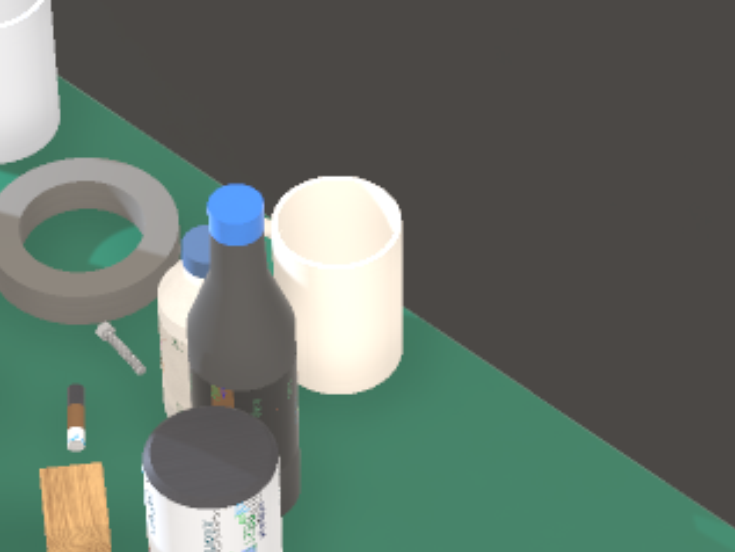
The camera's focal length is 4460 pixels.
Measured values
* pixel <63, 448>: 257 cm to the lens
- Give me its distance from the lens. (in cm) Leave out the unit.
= 257
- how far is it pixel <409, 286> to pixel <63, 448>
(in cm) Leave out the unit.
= 72
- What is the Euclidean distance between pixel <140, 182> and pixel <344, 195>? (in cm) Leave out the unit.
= 16
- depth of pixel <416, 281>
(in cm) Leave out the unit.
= 324
